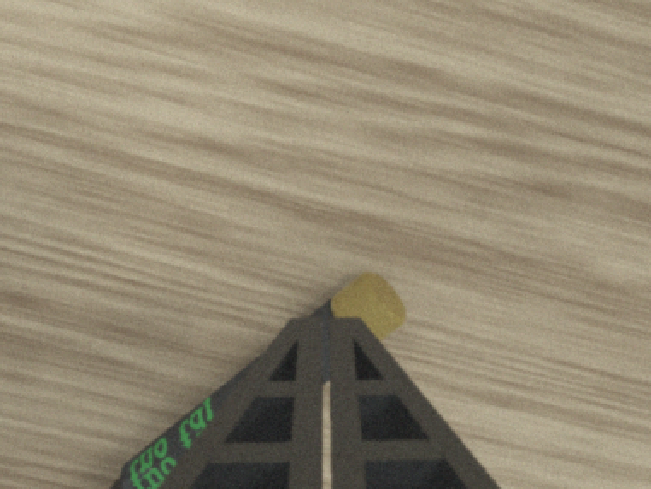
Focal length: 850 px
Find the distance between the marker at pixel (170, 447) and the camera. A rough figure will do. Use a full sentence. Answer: The marker at pixel (170, 447) is at a depth of 18 cm.
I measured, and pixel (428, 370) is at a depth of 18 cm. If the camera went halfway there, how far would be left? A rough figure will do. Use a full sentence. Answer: It works out to 9 cm.
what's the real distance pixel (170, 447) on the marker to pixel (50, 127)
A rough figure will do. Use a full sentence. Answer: Between pixel (170, 447) on the marker and pixel (50, 127), the distance is 7 cm.
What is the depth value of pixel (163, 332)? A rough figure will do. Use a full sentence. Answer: The camera sees pixel (163, 332) at a depth of 18 cm.
